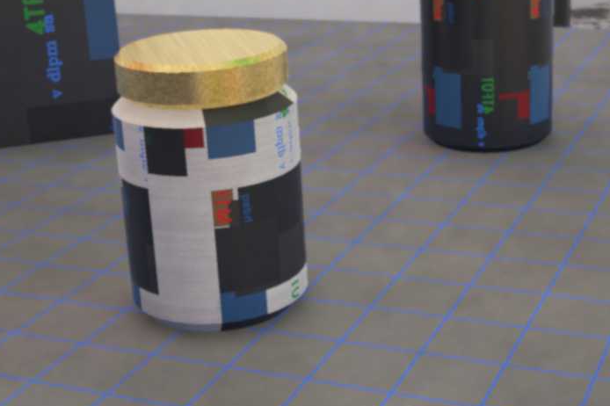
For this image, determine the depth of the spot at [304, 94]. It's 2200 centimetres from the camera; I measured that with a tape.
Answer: It looks closer to 72.3 centimetres, so I'd double-check that 2200 centimetres.
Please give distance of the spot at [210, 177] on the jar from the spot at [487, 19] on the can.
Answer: 22.3 centimetres
